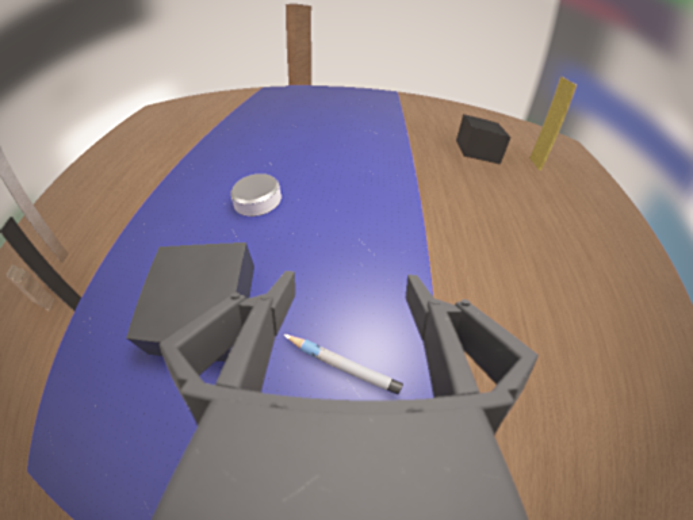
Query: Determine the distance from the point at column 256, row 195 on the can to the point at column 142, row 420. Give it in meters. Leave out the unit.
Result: 0.365
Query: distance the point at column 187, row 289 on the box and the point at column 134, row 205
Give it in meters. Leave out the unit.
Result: 2.342
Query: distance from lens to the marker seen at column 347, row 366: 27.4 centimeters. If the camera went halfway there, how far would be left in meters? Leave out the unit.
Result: 0.137
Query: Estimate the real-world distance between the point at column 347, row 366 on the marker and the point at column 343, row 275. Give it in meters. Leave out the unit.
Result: 0.13
